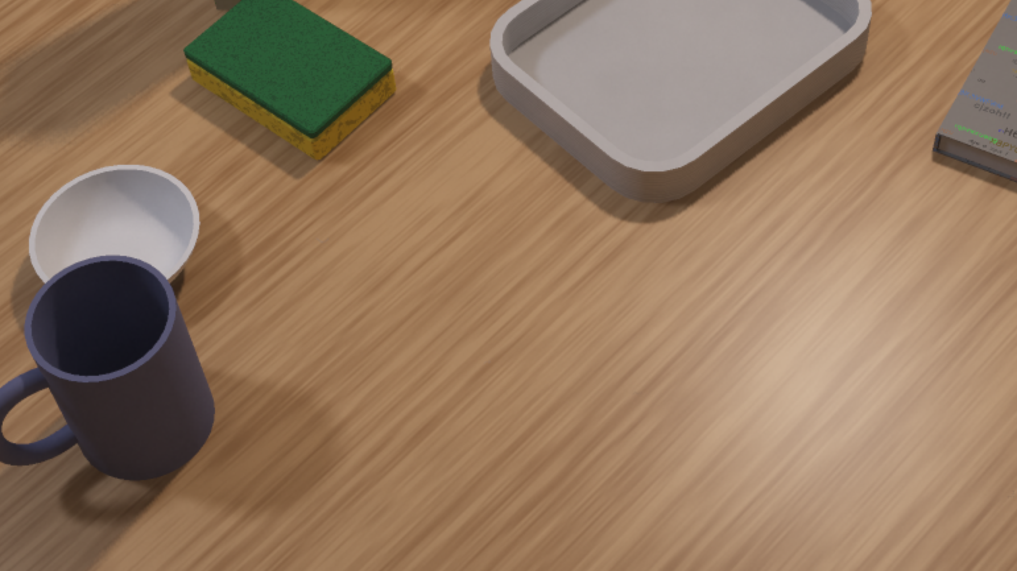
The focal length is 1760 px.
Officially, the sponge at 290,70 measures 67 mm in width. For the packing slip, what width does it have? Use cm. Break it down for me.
Physical size = 6.7 cm (from the question)
No estimate is needed, so the answer is 6.7 cm.
